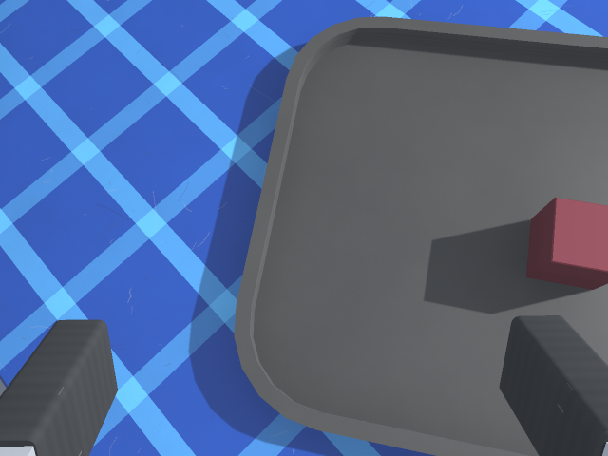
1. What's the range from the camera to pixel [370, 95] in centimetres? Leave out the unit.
27.2
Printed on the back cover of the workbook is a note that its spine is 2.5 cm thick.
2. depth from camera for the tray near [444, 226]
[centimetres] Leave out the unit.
24.7
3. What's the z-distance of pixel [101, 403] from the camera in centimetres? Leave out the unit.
8.7
